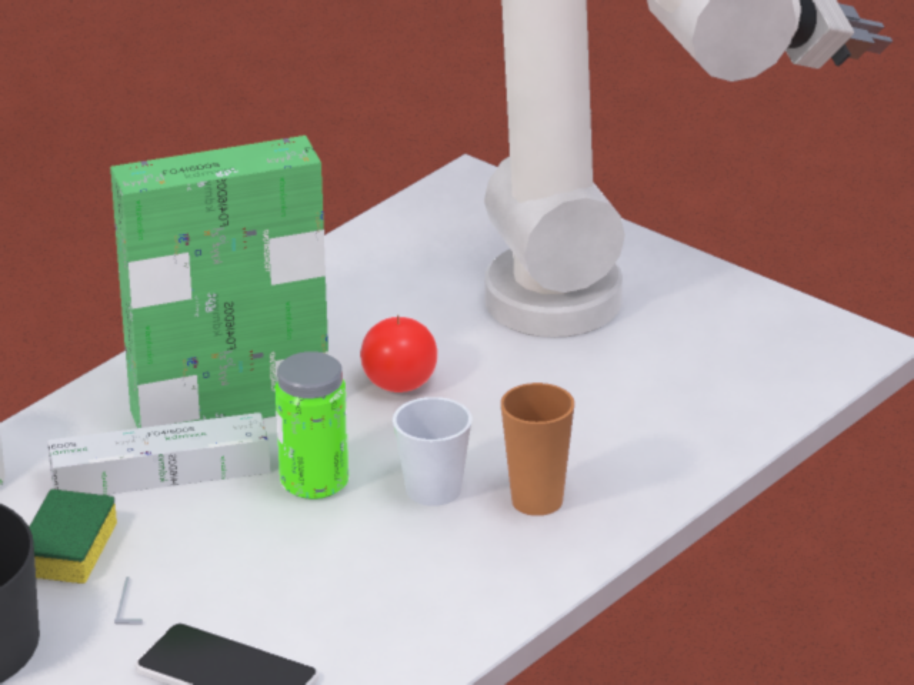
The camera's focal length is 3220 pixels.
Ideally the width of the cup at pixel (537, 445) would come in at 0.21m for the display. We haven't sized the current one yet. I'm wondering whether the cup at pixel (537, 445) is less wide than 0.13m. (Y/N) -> Y.
